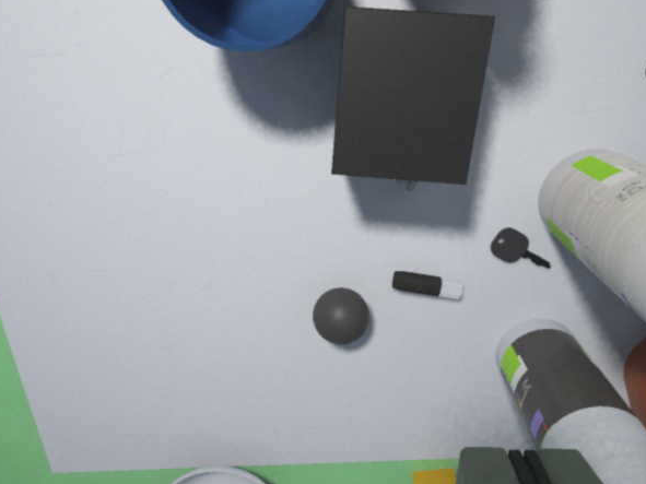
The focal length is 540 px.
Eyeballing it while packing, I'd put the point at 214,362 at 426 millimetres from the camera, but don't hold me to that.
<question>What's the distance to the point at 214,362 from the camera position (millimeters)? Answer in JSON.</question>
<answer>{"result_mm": 422}</answer>
